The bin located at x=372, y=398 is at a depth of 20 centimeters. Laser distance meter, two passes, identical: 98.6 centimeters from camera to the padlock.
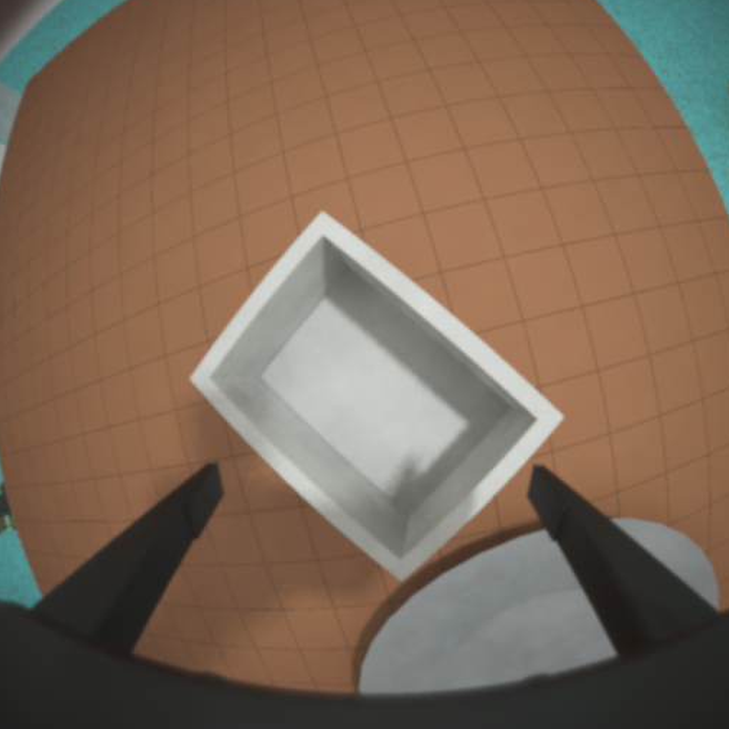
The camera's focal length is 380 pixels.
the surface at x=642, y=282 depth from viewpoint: 17.5 centimeters
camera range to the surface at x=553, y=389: 18.5 centimeters
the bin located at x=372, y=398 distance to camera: 20 centimeters
